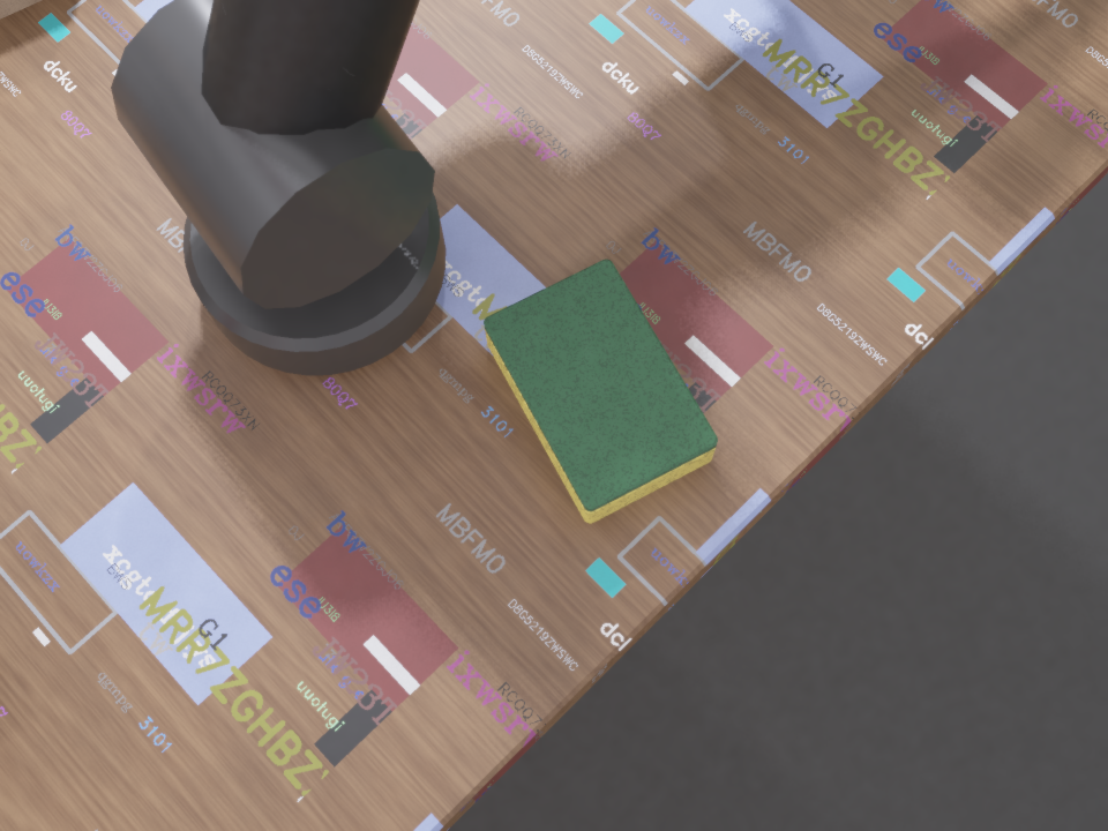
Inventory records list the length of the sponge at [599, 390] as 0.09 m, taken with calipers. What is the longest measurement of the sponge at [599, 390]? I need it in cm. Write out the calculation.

Actual size = 9.0 cm, as given
Answer: 9.0 cm
